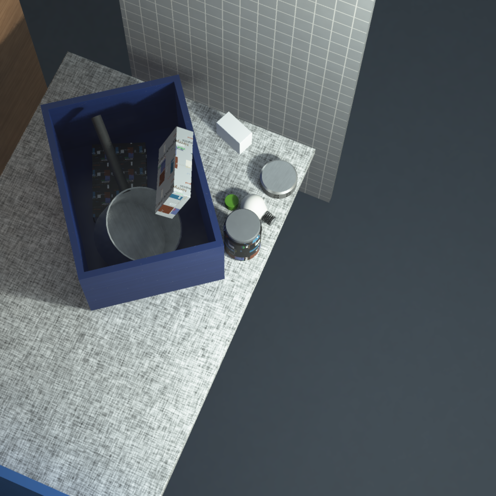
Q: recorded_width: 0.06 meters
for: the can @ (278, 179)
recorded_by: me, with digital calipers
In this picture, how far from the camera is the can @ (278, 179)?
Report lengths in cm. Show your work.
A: Actual size = 6.0 cm, as given
Opposite edges: (260, 179), (297, 179)
Size in pixels = 297 - 260 = 37 px
Focal length ≈ 1150 px
Distance = focal length * actual size / size in pixels = 1150 * 6.0 / 37 = 186.5 cm
